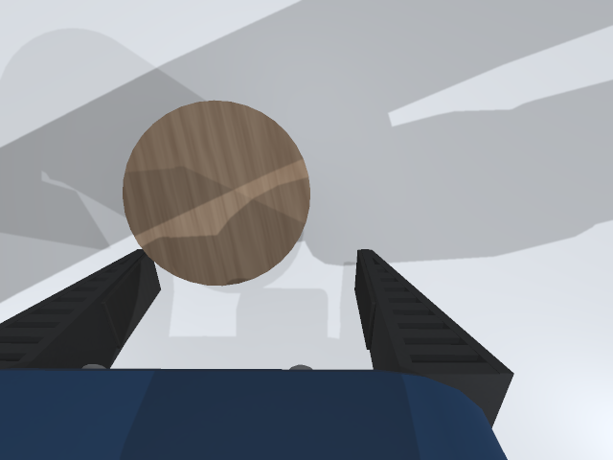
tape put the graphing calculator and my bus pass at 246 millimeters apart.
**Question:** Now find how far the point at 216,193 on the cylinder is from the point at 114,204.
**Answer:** around 58 millimeters

